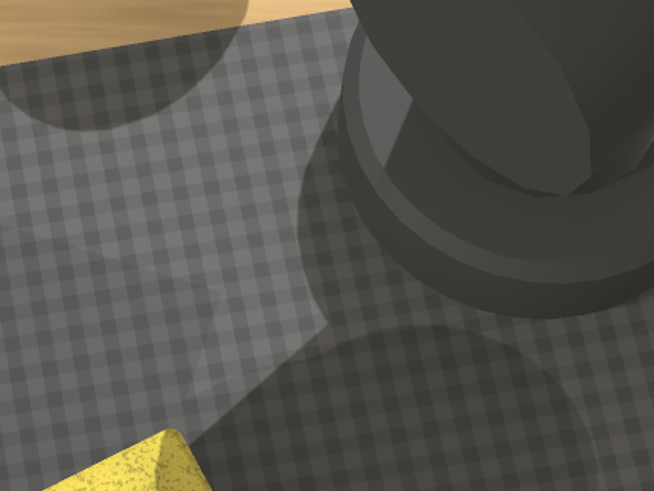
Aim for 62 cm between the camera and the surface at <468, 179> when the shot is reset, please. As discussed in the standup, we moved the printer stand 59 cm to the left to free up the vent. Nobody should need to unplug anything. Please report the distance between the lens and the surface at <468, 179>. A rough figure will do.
About 63 cm
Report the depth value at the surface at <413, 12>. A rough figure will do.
About 56 cm
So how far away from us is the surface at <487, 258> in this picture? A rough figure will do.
About 62 cm
